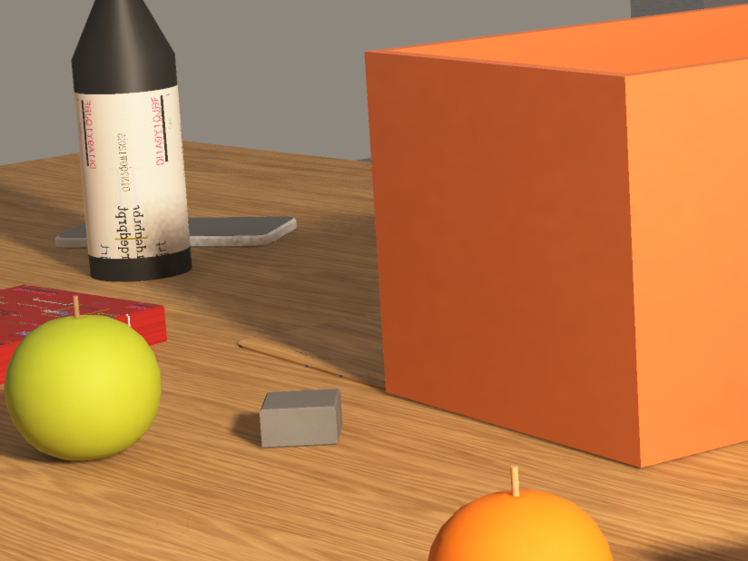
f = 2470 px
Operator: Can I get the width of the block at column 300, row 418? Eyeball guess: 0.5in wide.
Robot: 1.5in
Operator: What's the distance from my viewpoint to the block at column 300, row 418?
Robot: 44.8in
